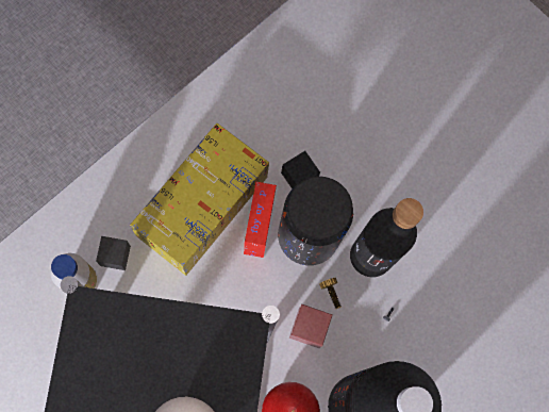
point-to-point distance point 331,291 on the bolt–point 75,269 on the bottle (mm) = 338
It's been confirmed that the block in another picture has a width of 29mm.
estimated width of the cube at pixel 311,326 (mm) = 44
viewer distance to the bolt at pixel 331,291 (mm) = 1012
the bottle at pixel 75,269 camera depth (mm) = 922
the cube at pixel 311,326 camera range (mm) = 976
